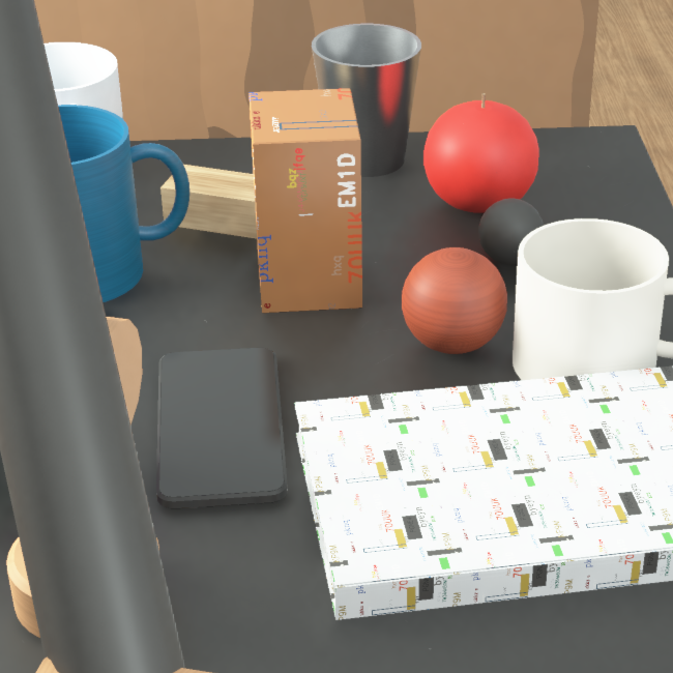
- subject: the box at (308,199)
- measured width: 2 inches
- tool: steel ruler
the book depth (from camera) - 26.2 inches
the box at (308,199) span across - 2 inches
